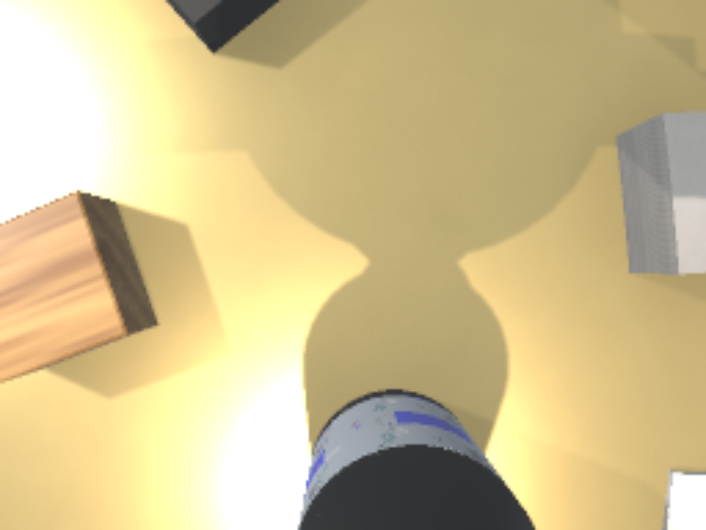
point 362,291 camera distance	30.1 cm
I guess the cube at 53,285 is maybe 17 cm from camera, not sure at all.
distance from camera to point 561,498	30.1 cm
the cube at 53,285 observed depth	25.5 cm
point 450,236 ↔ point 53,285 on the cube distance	13.2 cm
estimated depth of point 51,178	30.1 cm
